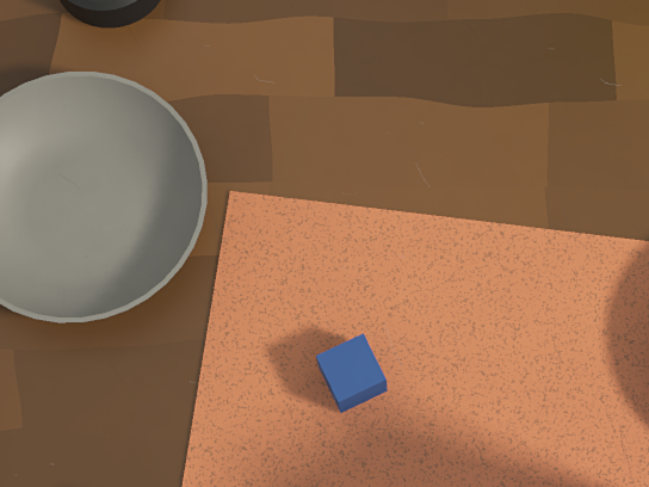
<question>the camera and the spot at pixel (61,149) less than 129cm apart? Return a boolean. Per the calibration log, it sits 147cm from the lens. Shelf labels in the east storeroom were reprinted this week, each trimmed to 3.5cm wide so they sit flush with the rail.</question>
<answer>False.</answer>
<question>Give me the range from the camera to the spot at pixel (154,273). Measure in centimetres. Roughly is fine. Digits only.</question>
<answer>142</answer>
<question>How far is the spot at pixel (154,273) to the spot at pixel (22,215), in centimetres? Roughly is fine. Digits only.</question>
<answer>11</answer>
